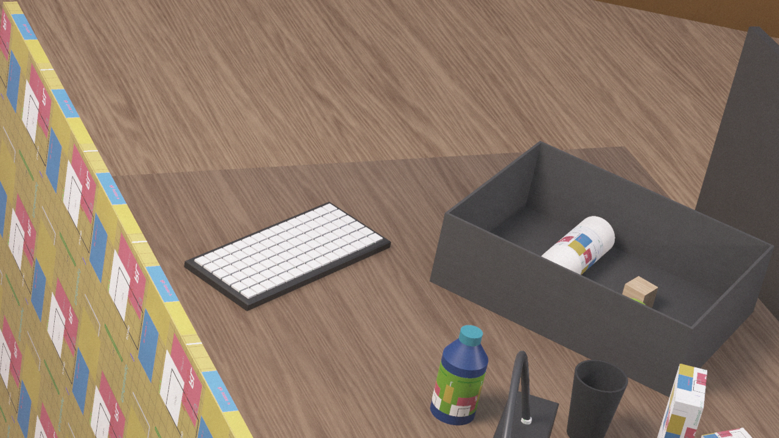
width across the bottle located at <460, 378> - 0.06 m
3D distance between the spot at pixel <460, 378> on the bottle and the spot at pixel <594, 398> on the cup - 0.18 m
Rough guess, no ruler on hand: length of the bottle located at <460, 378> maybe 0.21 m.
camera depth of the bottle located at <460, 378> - 2.97 m
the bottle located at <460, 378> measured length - 0.14 m
